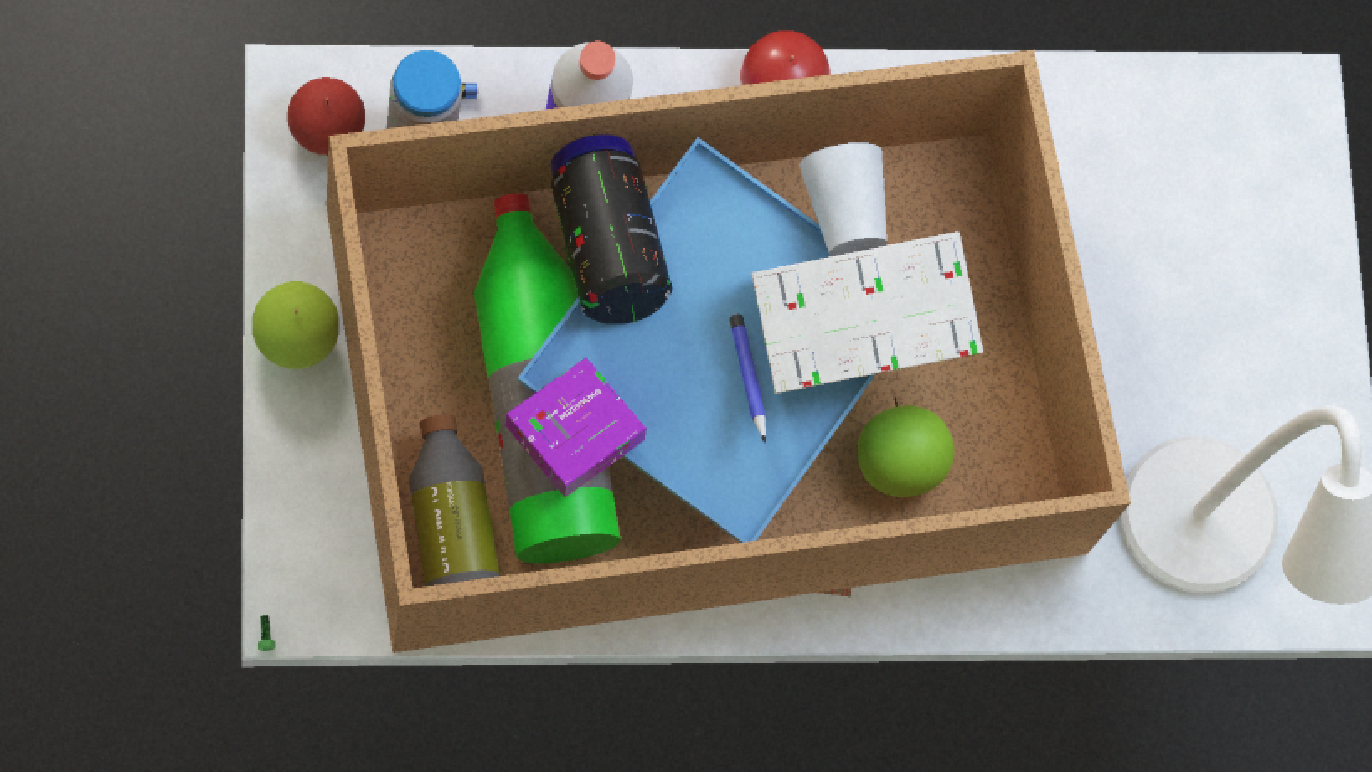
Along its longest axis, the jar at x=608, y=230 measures 0.16 m.
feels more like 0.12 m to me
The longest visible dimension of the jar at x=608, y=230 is 0.16 m.
